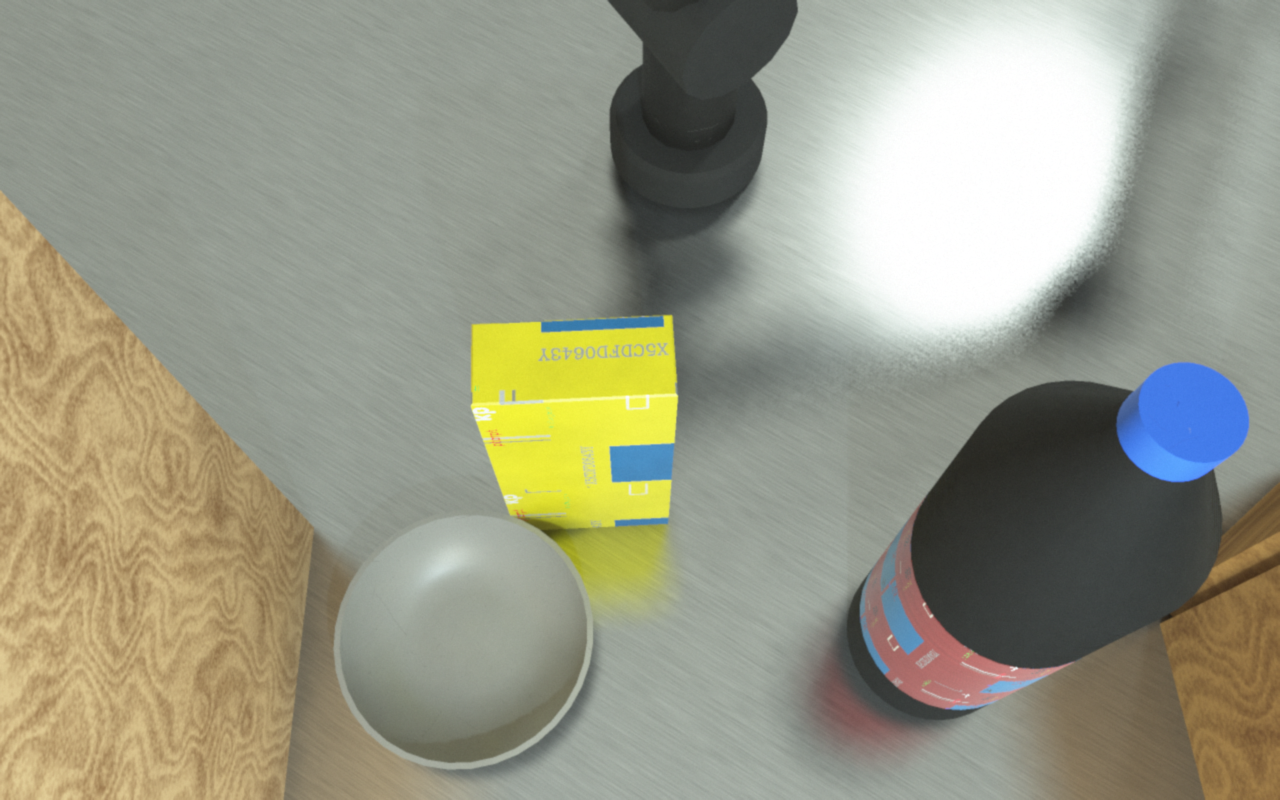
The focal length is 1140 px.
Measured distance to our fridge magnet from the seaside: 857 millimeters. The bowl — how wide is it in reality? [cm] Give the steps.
Depth ≈ 57.3 cm
Edges: (334, 639), (592, 639)
Size in pixels = 592 - 334 = 258 px
Physical size = depth × size in pixels / focal length = 57.3 × 258 / 1140 = 13.0 cm
